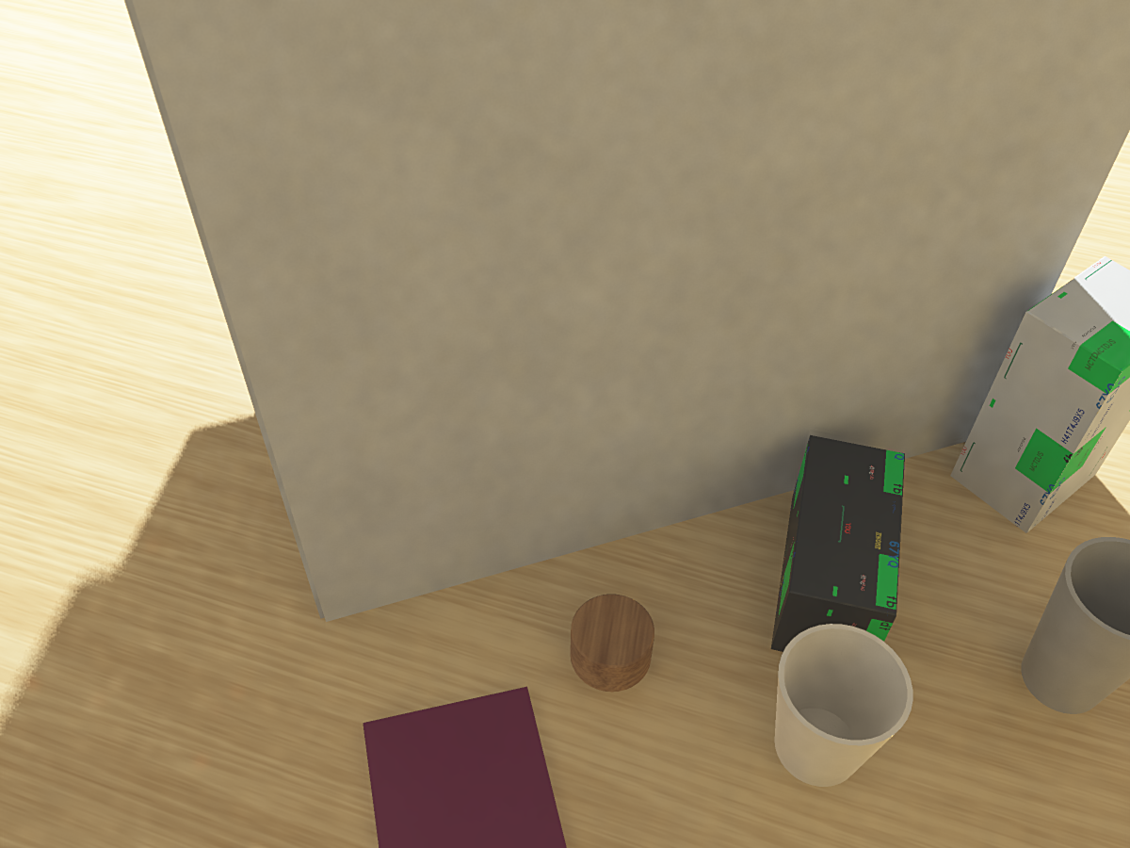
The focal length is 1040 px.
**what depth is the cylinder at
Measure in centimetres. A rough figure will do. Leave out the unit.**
63

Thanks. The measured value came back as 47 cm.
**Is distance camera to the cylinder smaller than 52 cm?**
yes

